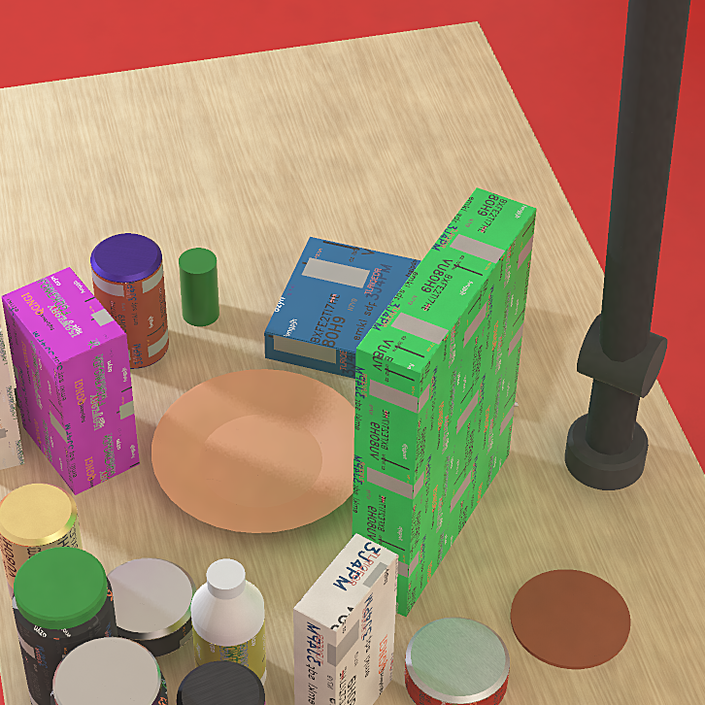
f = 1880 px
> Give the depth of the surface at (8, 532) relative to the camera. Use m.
1.5 metres
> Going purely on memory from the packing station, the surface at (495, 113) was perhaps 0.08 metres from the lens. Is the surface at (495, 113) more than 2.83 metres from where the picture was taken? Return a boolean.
false
